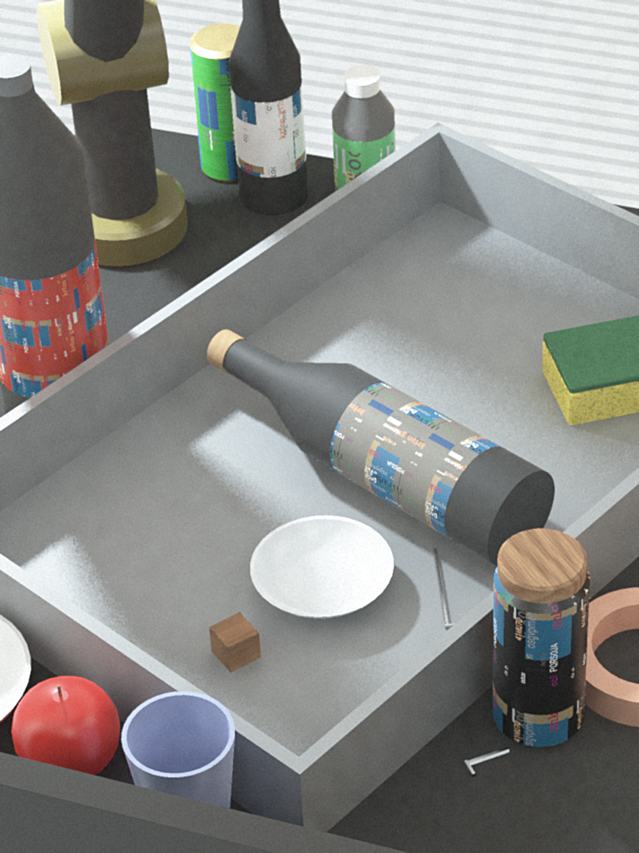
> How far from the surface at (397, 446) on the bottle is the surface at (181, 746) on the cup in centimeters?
I get 30 cm.
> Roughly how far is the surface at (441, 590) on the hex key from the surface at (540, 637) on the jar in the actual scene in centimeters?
Roughly 19 cm.
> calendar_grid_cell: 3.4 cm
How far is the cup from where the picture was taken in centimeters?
It's roughly 156 cm from the lens.
